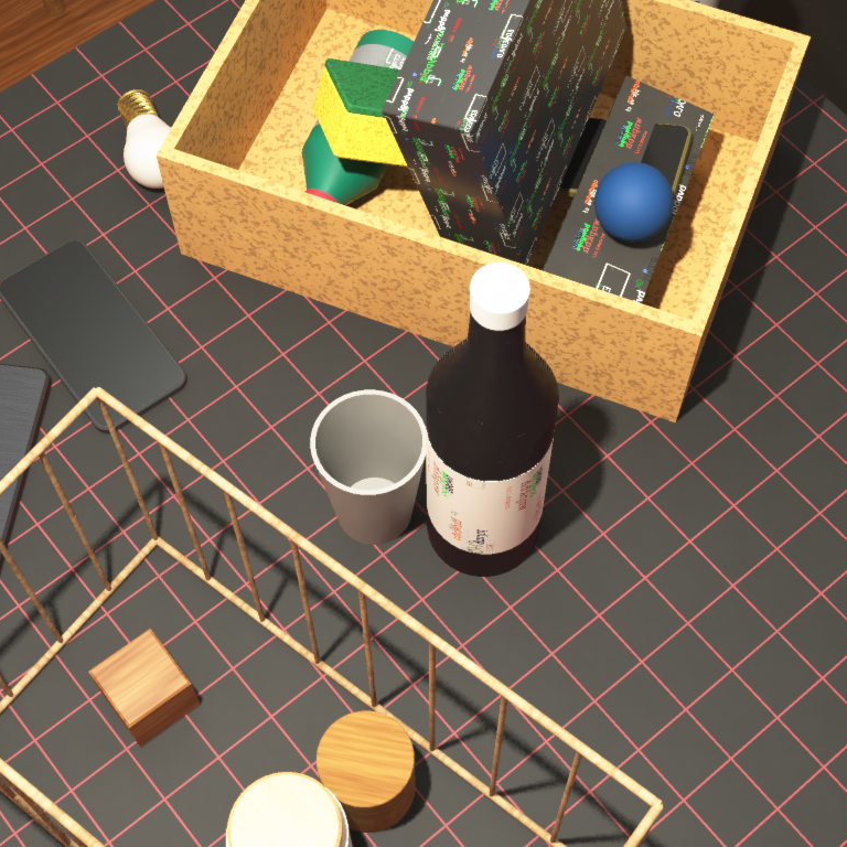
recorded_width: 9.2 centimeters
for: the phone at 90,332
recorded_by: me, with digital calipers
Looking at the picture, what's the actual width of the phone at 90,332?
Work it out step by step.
Physical size ≈ 9.2 cm (from the question)
No estimate is needed, so the answer is 9.2 cm.
